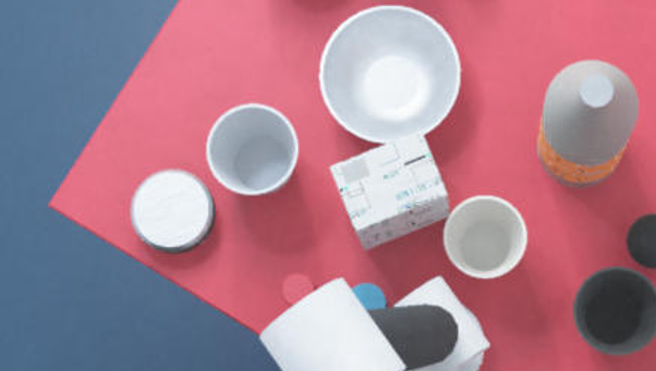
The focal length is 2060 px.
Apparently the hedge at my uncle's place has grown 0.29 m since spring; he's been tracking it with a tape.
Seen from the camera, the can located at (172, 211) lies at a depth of 2.12 m.
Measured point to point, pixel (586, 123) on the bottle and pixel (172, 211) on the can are 0.48 m apart.
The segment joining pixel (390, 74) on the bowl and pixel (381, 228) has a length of 0.21 m.
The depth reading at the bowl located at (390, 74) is 2.16 m.
